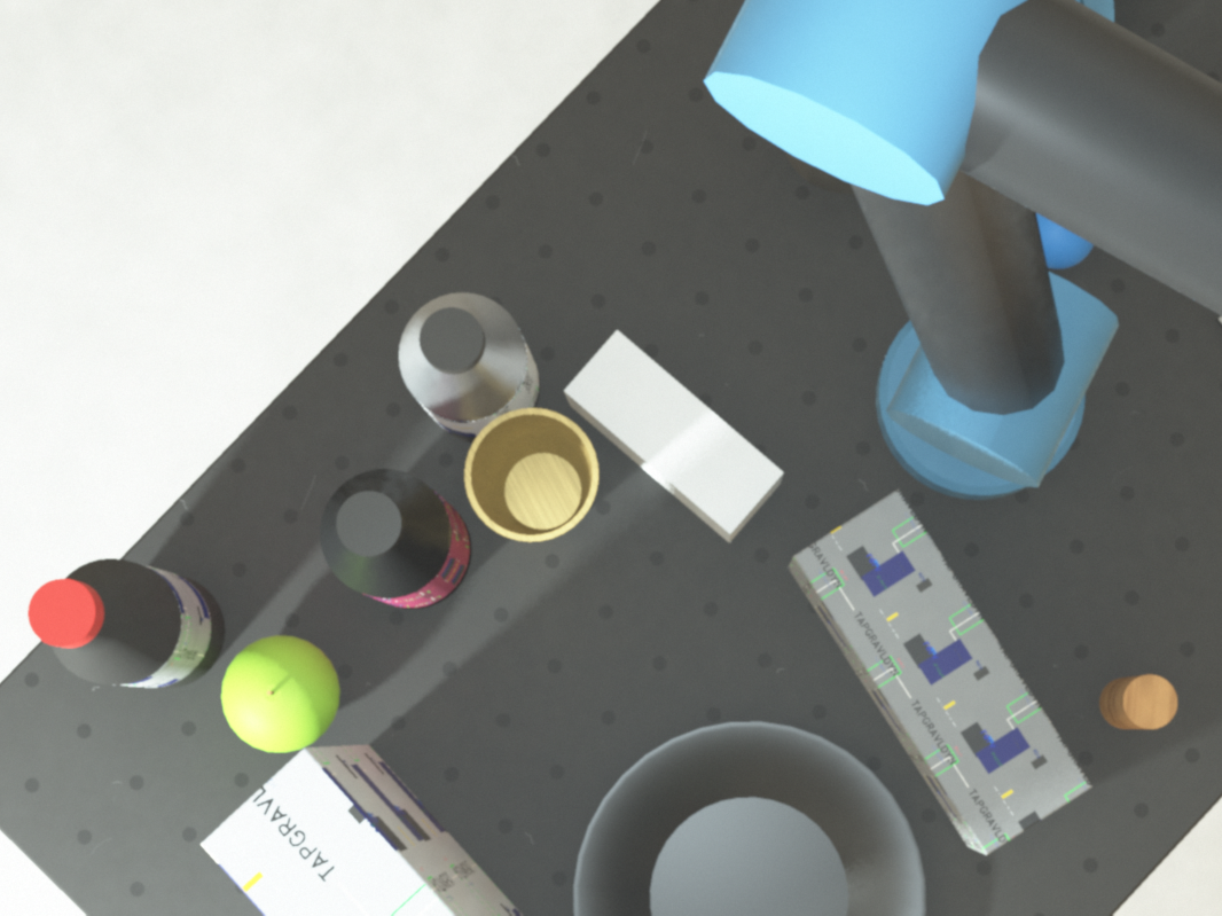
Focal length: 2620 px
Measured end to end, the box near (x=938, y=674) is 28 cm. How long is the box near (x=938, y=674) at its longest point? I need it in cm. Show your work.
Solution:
Physical span: about 28.0 cm (given)
So the length is 28.0 cm.
